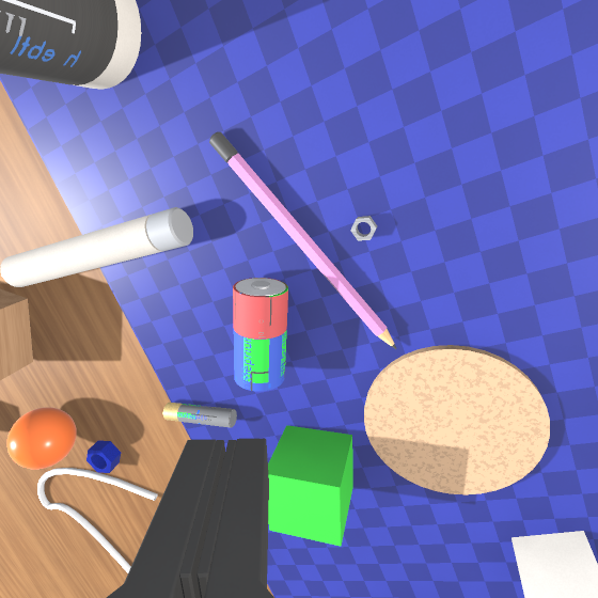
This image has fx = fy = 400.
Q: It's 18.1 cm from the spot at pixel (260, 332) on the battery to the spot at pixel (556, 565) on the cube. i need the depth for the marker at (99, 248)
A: 19.8 cm
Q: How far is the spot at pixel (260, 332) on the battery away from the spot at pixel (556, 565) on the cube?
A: 18.1 cm
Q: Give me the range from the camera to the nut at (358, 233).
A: 17.5 cm
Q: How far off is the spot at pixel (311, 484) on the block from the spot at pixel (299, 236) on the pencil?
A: 11.6 cm
